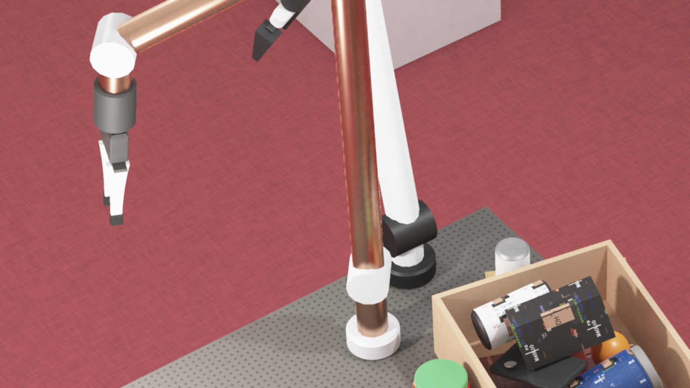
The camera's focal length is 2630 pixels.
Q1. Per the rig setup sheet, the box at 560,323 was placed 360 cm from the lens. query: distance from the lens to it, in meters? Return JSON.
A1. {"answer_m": 3.6}

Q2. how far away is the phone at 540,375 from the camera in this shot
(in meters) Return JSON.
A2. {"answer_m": 3.61}

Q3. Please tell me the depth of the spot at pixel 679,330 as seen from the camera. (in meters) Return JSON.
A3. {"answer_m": 4.92}

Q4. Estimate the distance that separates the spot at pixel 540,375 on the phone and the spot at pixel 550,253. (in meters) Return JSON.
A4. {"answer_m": 1.5}

